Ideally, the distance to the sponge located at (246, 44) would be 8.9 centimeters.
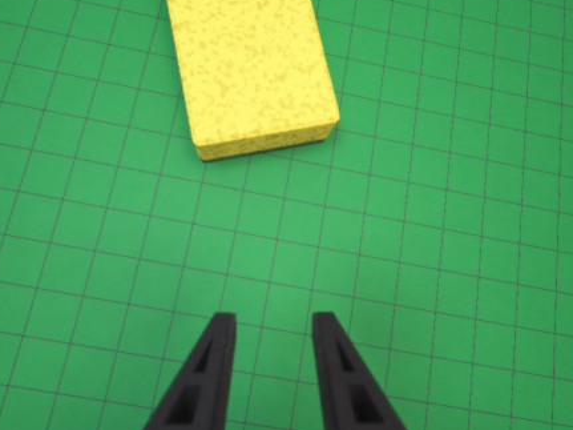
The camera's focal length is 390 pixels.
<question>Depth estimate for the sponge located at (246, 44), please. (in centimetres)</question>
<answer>About 18.2 centimeters</answer>
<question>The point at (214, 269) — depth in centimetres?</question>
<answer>About 19.9 centimeters</answer>
